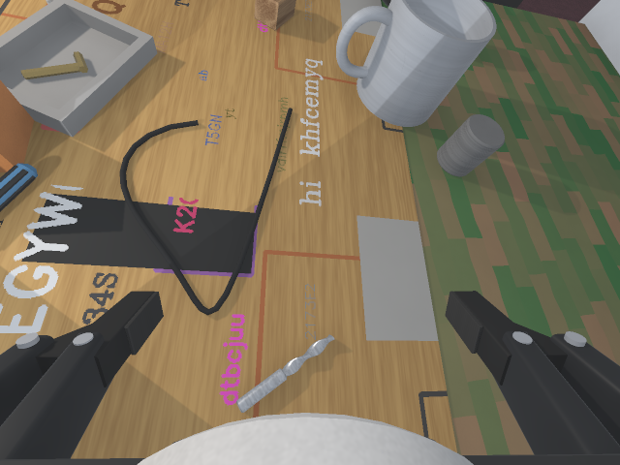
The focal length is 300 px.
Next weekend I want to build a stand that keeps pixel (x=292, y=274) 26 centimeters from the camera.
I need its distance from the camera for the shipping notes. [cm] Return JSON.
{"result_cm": 21.1}
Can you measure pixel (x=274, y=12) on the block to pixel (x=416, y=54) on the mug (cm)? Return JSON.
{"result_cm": 15.6}
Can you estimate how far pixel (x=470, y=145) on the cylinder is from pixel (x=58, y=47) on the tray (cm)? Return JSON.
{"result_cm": 35}
